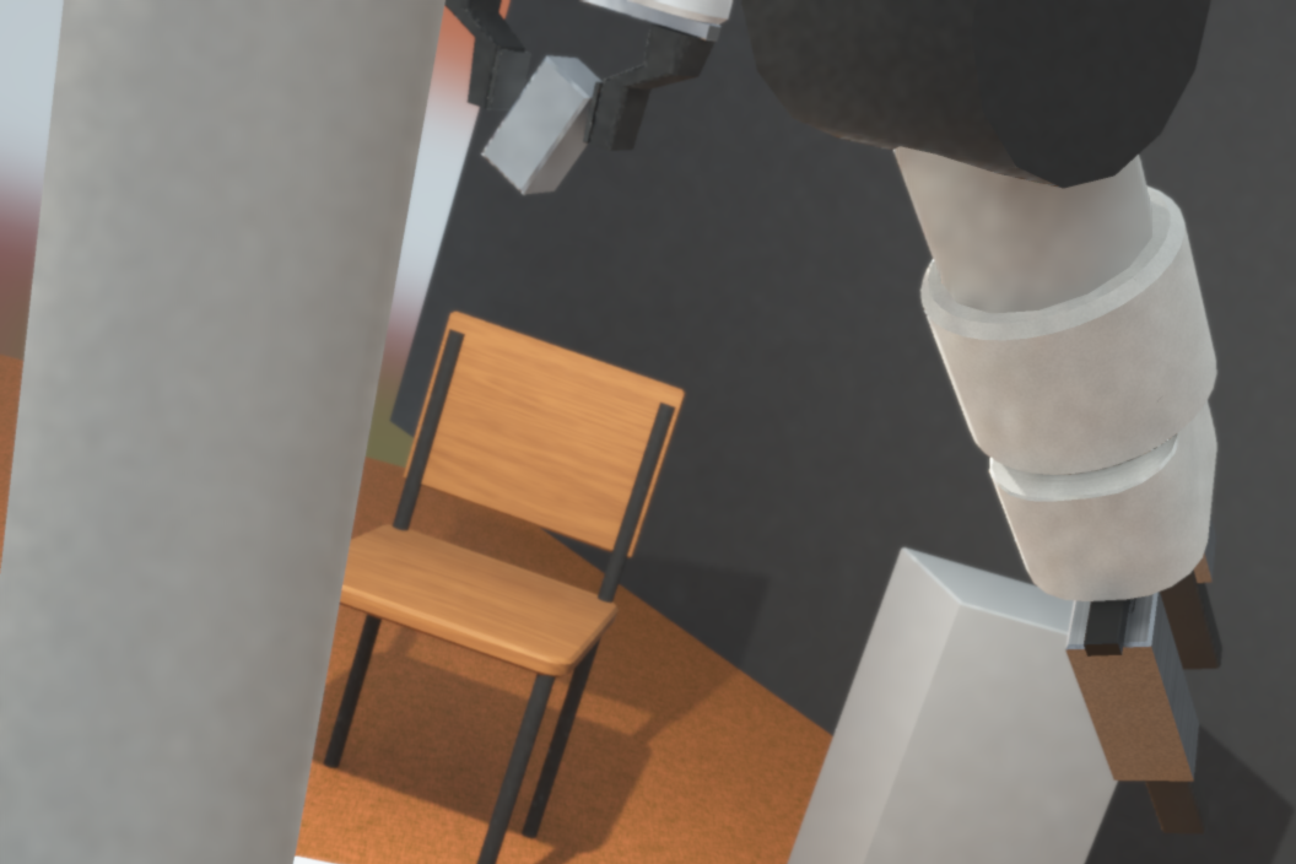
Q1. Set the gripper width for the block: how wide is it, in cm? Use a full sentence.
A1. The true width of the block is 3.1 cm.

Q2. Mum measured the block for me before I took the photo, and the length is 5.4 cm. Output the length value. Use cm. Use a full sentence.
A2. Along its longest axis, the block measures 5.4 cm.

